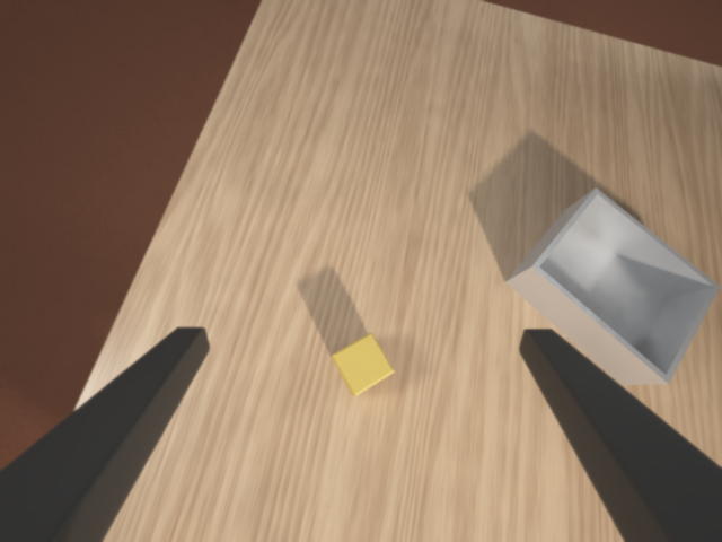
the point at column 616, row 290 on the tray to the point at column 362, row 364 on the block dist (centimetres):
24
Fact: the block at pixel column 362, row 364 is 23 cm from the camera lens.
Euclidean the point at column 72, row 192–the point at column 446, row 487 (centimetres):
148
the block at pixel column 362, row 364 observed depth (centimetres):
23
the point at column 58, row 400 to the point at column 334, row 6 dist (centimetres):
123
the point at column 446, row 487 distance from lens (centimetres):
24
